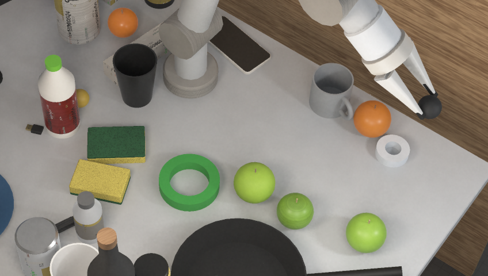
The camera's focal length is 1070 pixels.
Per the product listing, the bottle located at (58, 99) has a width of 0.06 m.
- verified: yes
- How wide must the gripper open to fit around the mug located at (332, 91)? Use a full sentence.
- For the mug located at (332, 91), the width is 0.07 m.
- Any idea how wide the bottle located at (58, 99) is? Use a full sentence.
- The bottle located at (58, 99) measures 0.06 m across.
